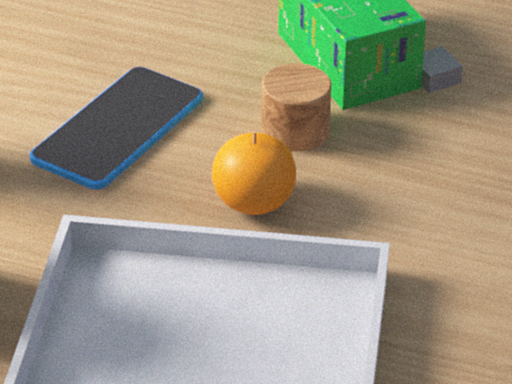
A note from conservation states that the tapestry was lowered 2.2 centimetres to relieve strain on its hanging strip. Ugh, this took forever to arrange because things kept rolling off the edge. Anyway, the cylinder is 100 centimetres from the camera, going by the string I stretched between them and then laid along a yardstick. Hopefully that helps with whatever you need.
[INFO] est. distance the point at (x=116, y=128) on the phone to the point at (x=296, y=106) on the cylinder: 10.9 centimetres.
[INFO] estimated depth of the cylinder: 100 centimetres.
